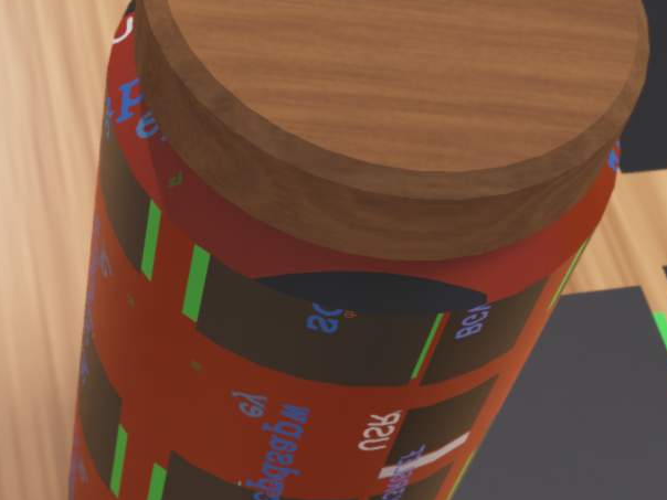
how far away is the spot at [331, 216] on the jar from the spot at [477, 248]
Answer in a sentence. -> The segment joining the spot at [331, 216] on the jar and the spot at [477, 248] has a length of 1.7 cm.
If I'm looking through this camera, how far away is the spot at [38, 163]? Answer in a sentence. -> Seen from the camera, the spot at [38, 163] lies at a depth of 31.3 cm.
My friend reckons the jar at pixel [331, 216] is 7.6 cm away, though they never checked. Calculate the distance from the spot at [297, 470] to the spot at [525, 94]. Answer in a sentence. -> The Euclidean distance from the spot at [297, 470] to the spot at [525, 94] measures 6.2 cm.
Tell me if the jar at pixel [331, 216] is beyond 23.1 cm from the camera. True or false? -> False
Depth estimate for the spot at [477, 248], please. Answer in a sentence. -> The distance from the camera to the spot at [477, 248] is 16.4 cm.
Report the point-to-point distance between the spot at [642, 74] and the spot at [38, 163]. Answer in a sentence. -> The Euclidean distance from the spot at [642, 74] to the spot at [38, 163] measures 17.3 cm.
